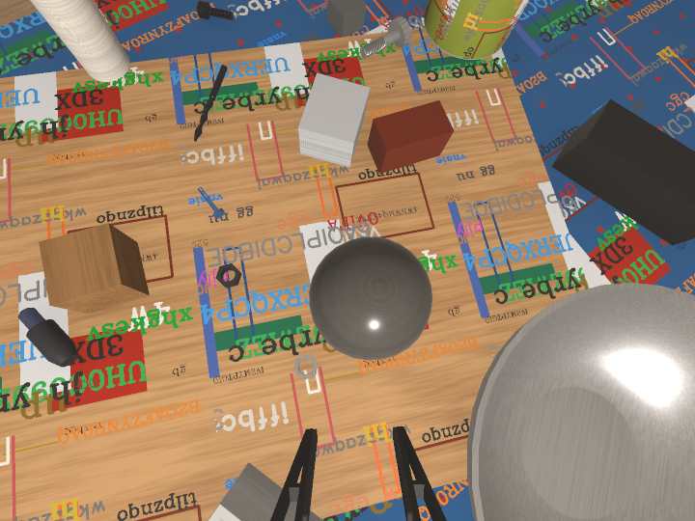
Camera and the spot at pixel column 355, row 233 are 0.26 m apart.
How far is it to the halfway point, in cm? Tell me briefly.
It works out to 13 centimeters.
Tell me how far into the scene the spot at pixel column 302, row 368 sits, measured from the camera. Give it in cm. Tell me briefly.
23.6 centimeters from the camera.
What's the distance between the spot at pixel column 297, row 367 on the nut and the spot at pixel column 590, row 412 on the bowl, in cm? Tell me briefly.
17.9 centimeters
